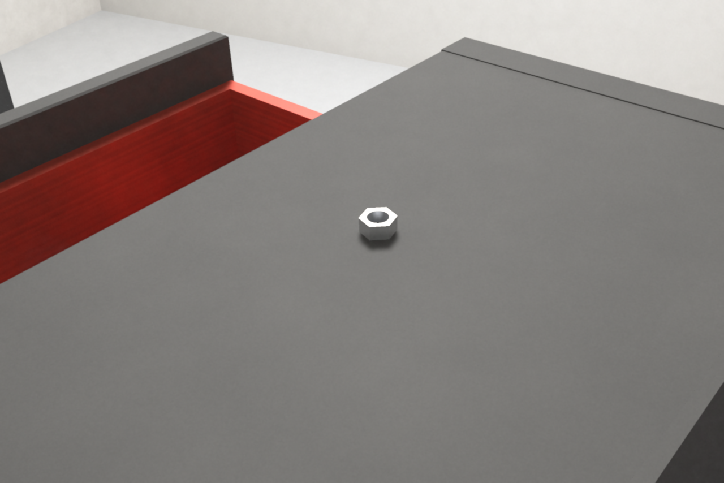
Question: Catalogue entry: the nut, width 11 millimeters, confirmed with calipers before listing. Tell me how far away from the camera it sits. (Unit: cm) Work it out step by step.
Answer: Physical size = 1.1 cm (as stated)
Edge pixels: (359, 225), (396, 223)
Size in the image = sqrt((396 - 359)^2 + (225 - 223)^2) = 37 px
Focal length ≈ 820 px
Distance from the camera = focal length * physical size / size in the image = 820 * 1.1 / 37 = 24.4 cm
